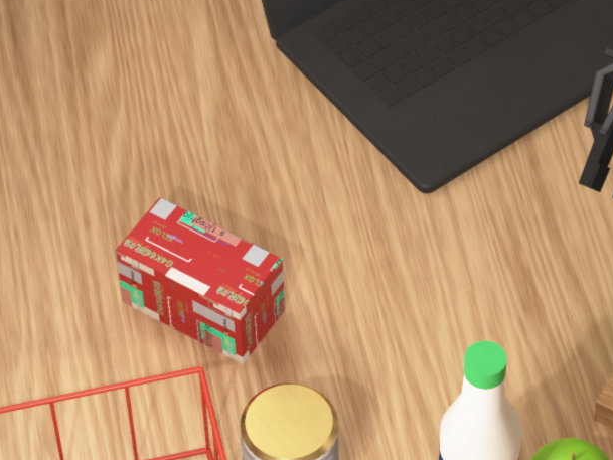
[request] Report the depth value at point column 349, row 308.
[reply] 2.08 metres.
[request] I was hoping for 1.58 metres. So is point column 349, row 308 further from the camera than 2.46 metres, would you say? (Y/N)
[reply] N.
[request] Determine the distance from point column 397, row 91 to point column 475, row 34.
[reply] 0.1 metres.
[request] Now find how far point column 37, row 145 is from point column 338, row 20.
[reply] 0.3 metres.
